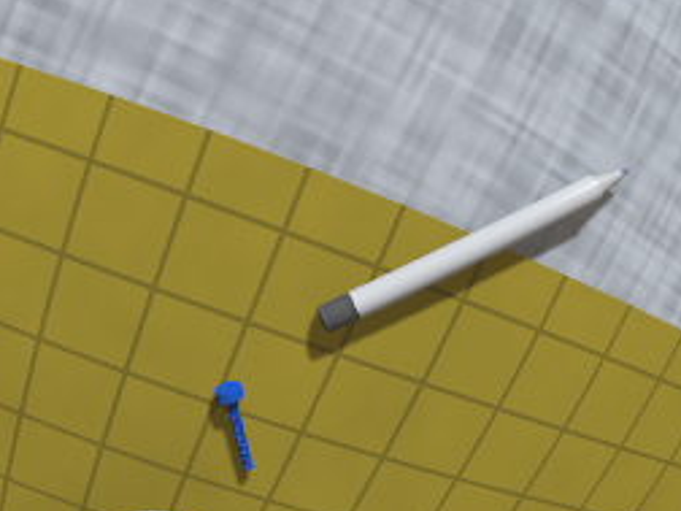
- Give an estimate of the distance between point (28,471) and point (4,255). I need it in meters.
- Around 0.087 m.
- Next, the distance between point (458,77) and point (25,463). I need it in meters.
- Around 0.208 m.
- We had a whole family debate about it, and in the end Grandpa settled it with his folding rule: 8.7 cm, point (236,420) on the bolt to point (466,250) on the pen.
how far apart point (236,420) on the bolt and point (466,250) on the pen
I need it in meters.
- 0.087 m.
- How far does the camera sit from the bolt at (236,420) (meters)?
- Around 0.187 m.
